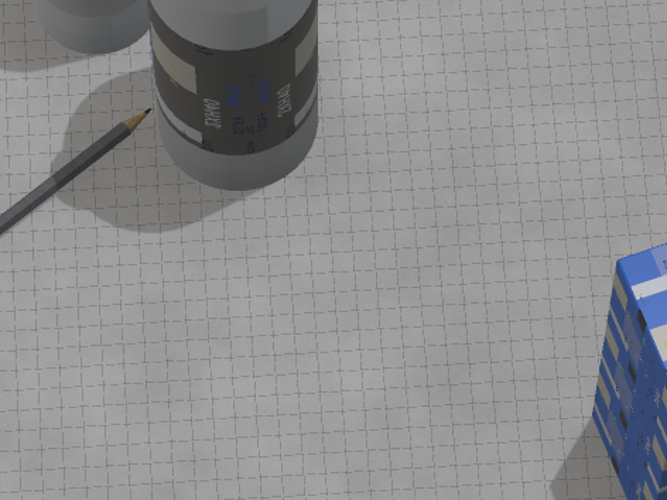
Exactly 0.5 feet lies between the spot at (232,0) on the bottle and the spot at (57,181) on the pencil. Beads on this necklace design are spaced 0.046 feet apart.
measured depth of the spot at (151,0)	4.5 feet.
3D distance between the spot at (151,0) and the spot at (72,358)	0.5 feet.
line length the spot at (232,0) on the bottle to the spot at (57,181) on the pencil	0.5 feet.
